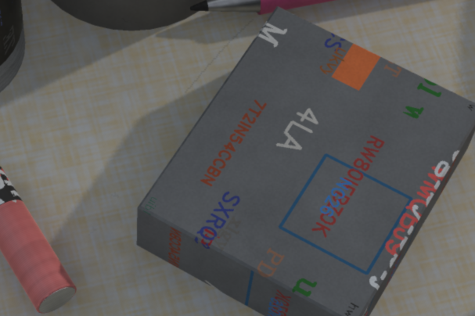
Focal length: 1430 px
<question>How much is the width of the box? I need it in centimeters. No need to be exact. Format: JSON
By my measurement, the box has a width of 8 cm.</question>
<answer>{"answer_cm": 8}</answer>
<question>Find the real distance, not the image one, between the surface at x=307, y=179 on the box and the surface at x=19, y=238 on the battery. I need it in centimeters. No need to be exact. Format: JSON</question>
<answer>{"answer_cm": 10}</answer>
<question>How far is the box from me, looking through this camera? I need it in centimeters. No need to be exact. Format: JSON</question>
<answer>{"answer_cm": 46}</answer>
